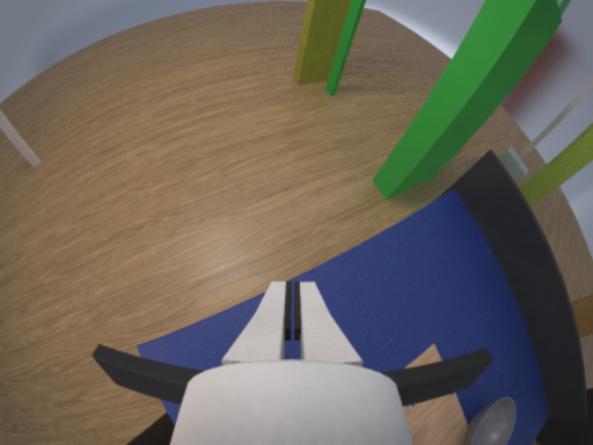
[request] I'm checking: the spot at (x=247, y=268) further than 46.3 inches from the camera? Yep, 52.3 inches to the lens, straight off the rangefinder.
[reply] yep
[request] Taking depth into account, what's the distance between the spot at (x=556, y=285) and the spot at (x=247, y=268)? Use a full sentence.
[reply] The vector from the spot at (x=556, y=285) to the spot at (x=247, y=268) has a length of 54.1 inches.
